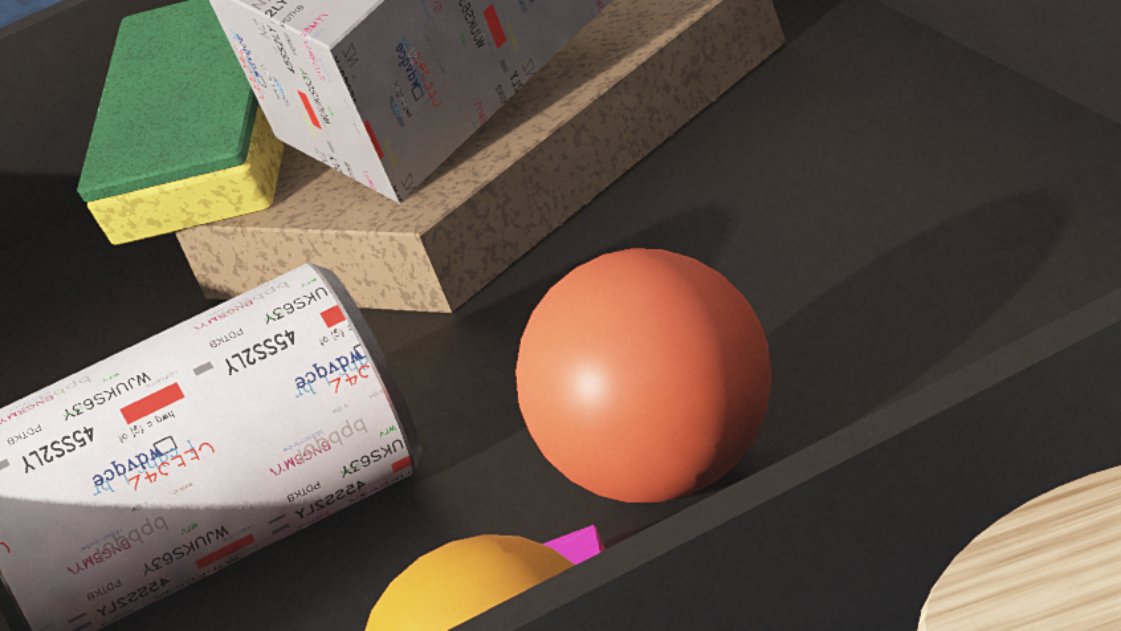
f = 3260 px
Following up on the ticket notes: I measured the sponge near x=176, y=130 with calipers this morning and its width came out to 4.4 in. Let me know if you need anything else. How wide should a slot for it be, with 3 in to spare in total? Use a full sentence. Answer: That would be 7.4 in.
